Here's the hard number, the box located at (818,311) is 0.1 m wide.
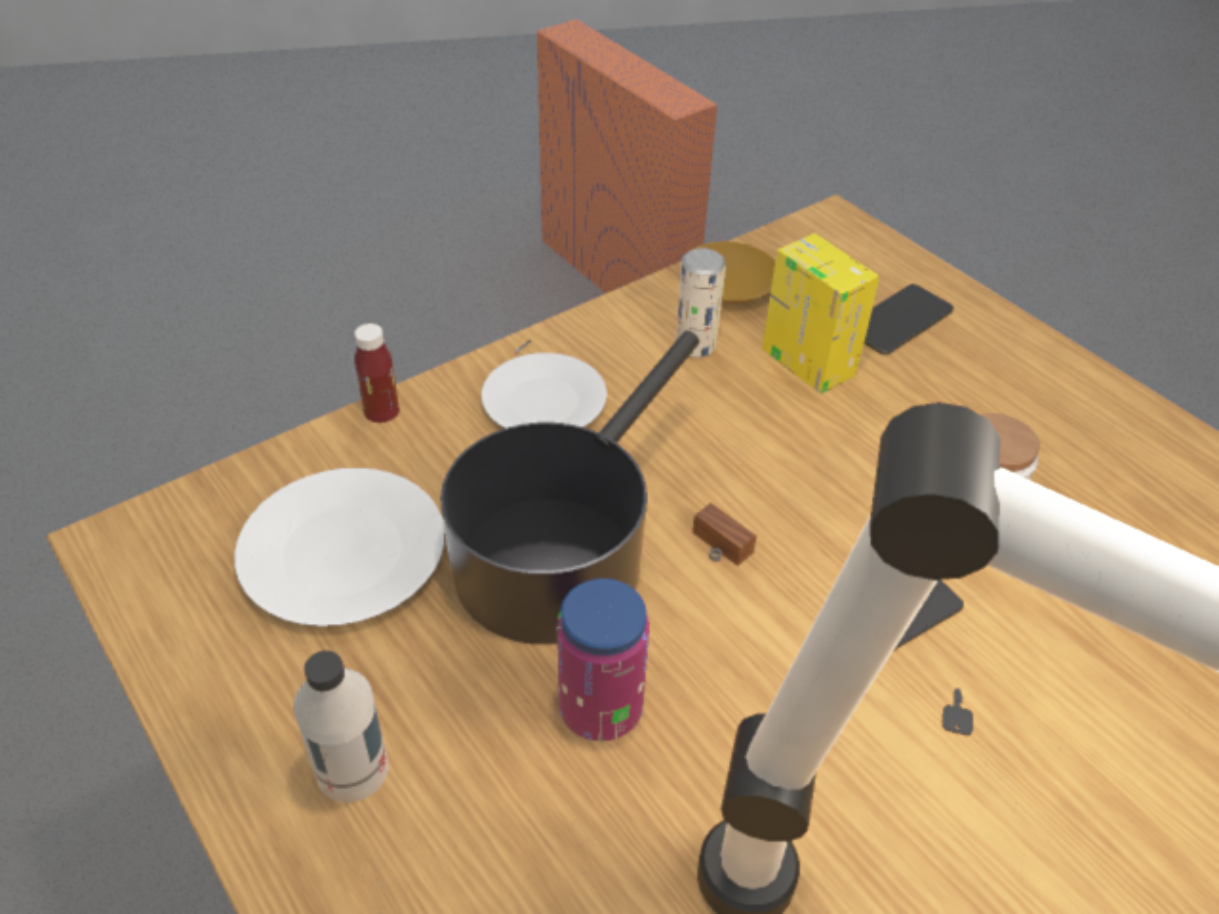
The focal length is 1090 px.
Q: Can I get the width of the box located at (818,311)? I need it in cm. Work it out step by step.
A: Real size = 10.0 cm, as given
No estimate is needed, so the answer is 10.0 cm.
